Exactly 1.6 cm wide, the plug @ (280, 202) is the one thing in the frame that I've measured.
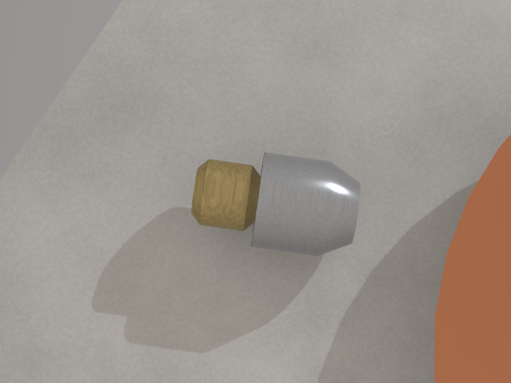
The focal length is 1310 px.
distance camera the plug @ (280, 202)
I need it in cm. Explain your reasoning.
Physical span = 1.6 cm, as given
Edge pixels: (269, 248), (282, 155)
Span in the image = sqrt((282 - 269)^2 + (248 - 155)^2) = 94 px
Depth = focal length * physical span / span in the image = 1310 * 1.6 / 94 = 22.3 cm
